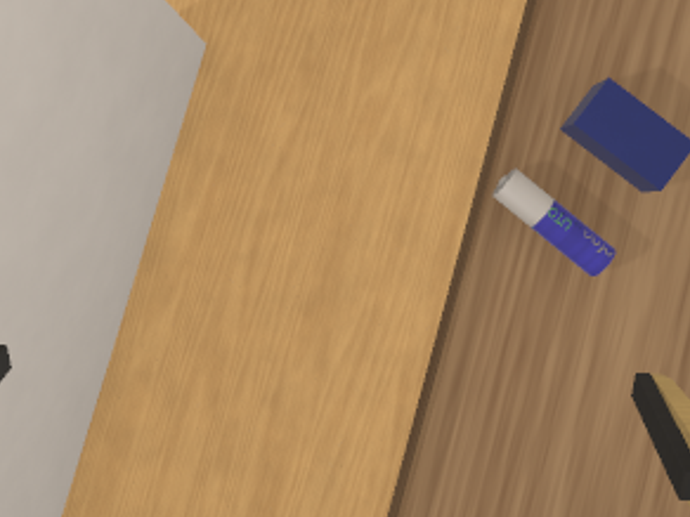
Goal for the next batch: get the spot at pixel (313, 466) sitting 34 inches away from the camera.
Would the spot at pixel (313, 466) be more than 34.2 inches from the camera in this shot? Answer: Yes.
